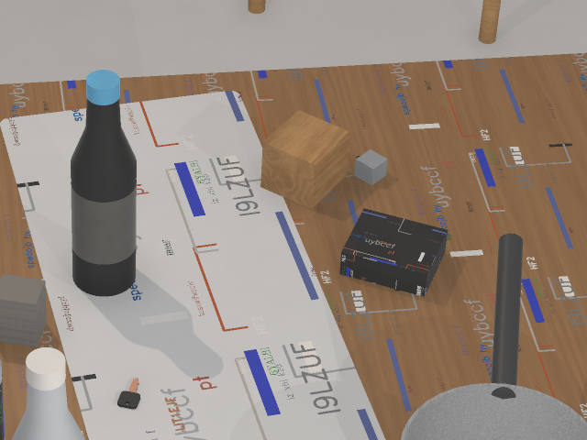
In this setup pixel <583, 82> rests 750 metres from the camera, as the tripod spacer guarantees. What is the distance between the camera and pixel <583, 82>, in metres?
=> About 2.38 metres, going by the photo. Is 750 metres a typo?
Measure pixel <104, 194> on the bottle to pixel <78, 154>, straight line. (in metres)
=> Approximately 0.04 metres.
